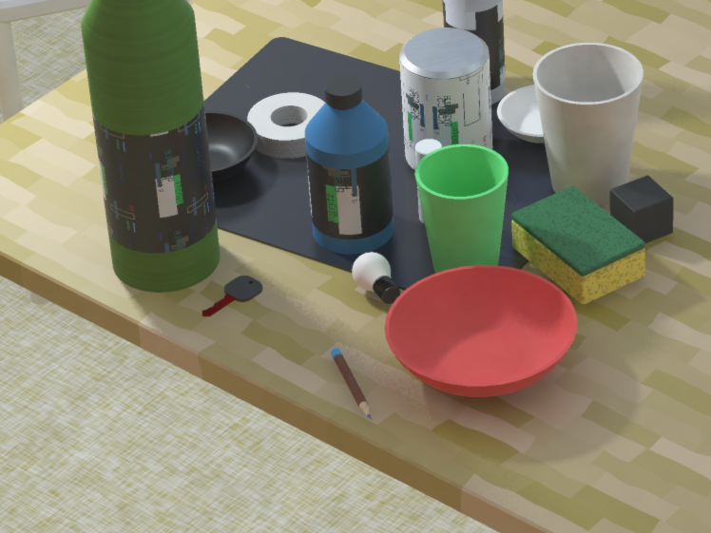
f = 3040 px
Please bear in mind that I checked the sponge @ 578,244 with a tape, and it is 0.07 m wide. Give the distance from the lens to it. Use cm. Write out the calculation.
Actual span = 7.0 cm (your figure)
Endpoints: (550, 278), (606, 211)
Span in the image = √((606 - 550)² + (278 - 211)²) = 87 px
Depth = focal length × actual span / span in the image = 3040 × 7.0 / 87 = 244.6 cm
